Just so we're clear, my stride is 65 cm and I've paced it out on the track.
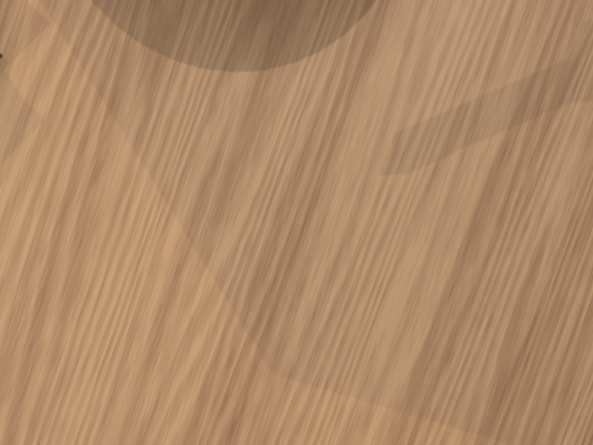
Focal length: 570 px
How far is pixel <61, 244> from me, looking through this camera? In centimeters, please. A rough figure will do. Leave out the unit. 19
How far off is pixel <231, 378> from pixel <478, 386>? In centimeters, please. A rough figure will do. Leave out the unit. 9
